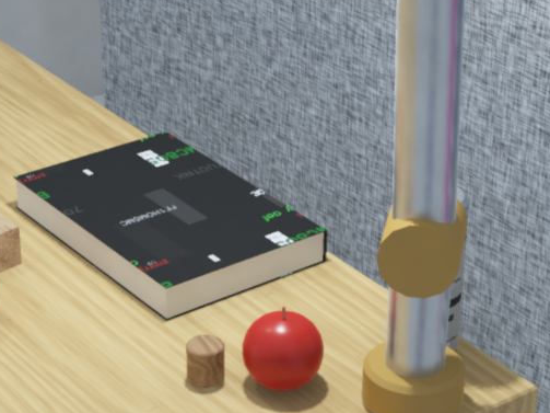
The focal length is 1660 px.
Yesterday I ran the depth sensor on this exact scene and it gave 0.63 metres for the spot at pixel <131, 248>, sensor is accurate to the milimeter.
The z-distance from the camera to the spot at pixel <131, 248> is 0.63 metres.
